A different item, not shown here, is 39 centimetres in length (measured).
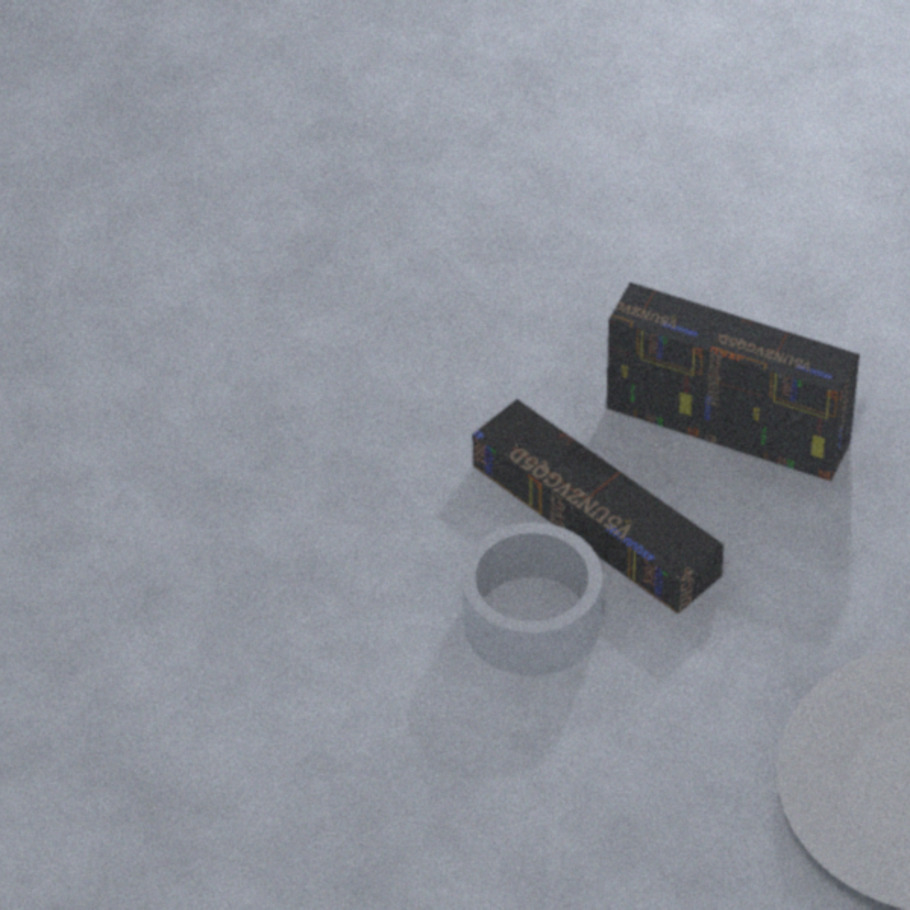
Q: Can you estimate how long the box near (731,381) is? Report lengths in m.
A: 0.18
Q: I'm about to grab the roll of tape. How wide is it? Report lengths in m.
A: 0.09
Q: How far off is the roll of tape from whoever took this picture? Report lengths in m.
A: 2.47
